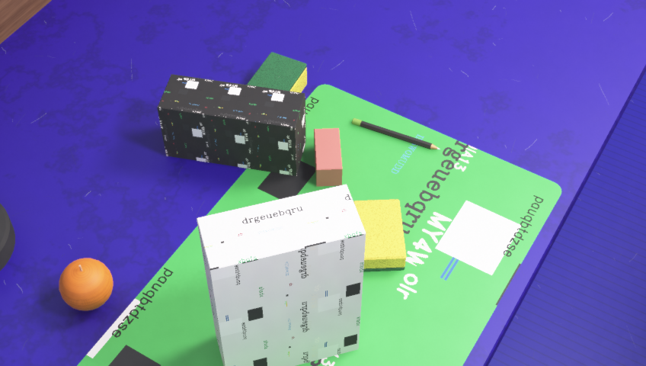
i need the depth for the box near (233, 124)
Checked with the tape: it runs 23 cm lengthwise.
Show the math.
Real size = 23.0 cm (from the question)
Opposite edges: (158, 114), (305, 135)
Size in pixels = sqrt((305 - 158)^2 + (135 - 114)^2) = 148 px
Focal length ≈ 950 px
Depth = focal length * real size / size in pixels = 950 * 23.0 / 148 = 147.6 cm
